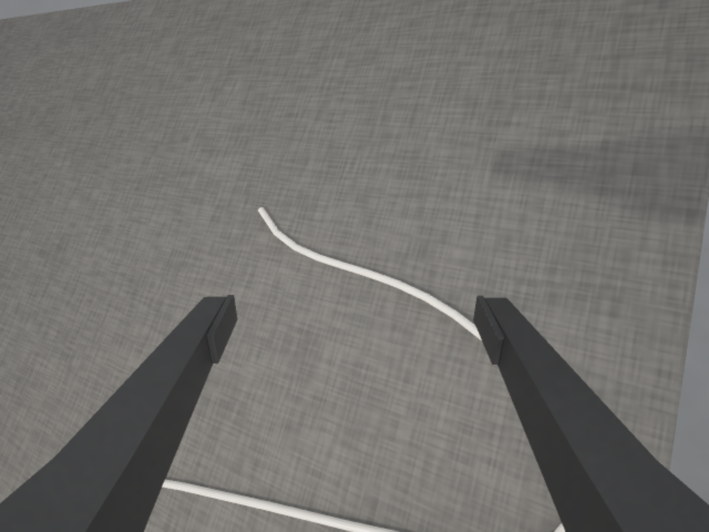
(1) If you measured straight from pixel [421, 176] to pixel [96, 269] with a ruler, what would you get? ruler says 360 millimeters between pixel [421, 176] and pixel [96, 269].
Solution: 360 millimeters
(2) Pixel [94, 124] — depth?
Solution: 540 millimeters
